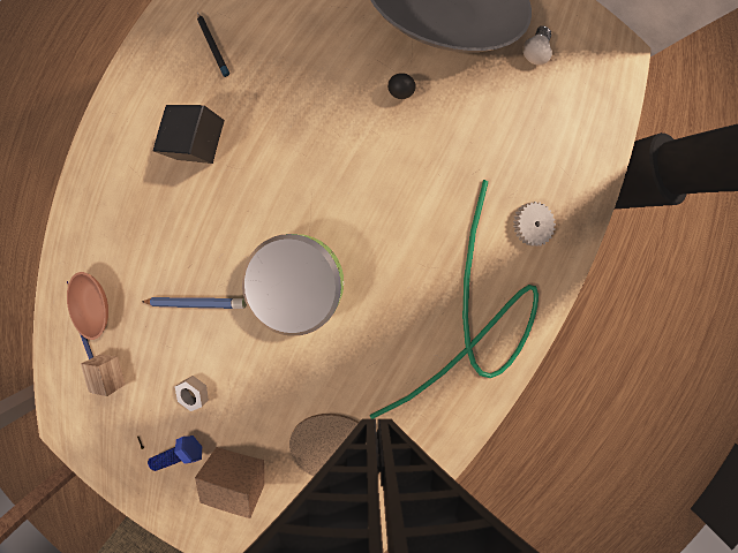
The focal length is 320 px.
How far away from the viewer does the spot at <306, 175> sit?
27.4 cm
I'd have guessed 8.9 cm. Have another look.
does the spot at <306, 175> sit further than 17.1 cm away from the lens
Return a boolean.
True
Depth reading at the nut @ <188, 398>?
29.7 cm
